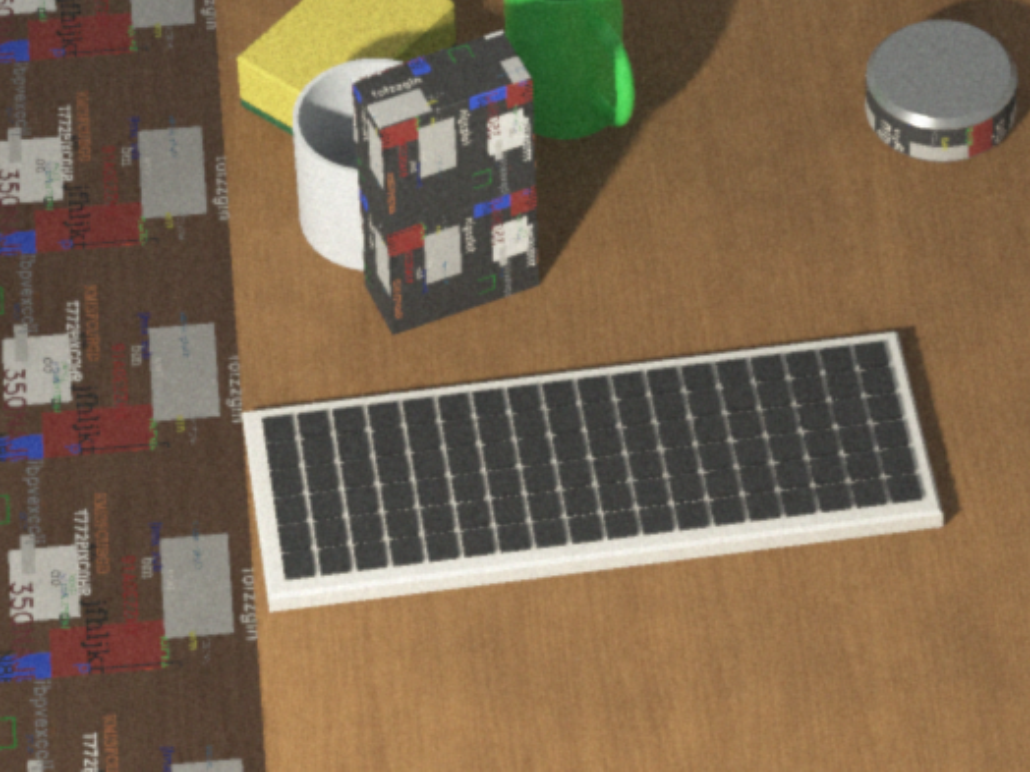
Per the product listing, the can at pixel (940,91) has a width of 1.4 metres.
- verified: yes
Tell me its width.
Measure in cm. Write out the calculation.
1.4 metres can't be right, so I'll go by the picture.
Distance from the camera ≈ 322.5 cm
Edges: (865, 90), (1015, 90)
Apparent span = 1015 - 865 = 150 px
Focal length ≈ 5760 px
True span = distance from the camera × apparent span / focal length = 322.5 × 150 / 5760 = 8.4 cm
